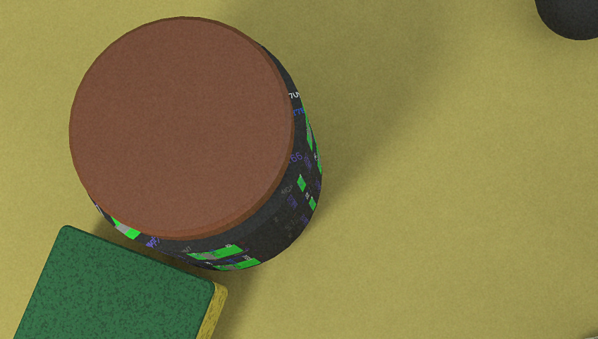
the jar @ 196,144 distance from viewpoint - 0.324 m.
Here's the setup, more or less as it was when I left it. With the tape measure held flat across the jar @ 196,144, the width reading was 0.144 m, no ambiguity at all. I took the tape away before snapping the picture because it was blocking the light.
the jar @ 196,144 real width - 0.144 m.
